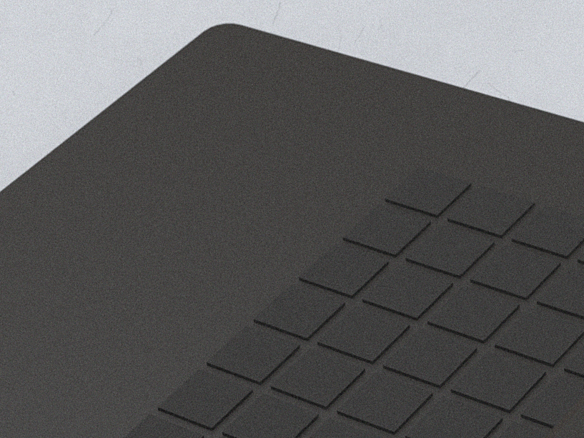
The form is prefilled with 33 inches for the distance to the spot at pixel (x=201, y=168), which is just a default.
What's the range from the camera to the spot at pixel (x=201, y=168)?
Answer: 27.8 inches.
